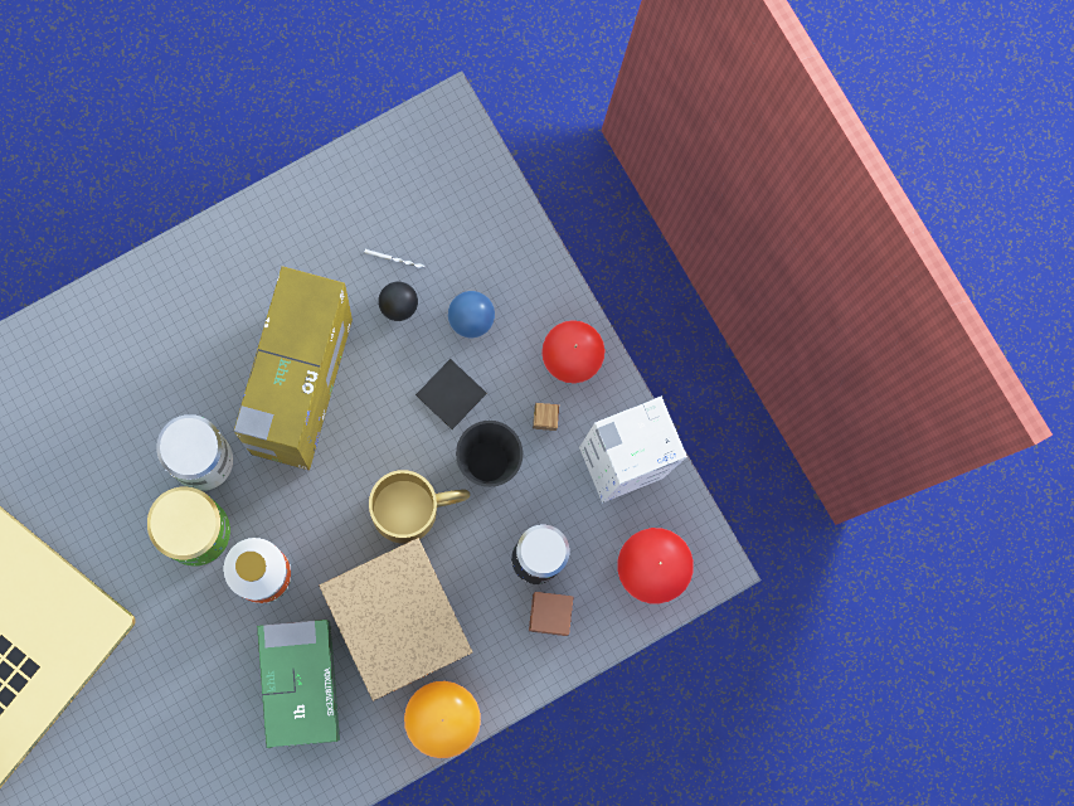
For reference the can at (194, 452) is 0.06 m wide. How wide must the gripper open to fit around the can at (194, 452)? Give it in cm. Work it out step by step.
Real size ≈ 6.0 cm (given)
Answer: 6.0 cm
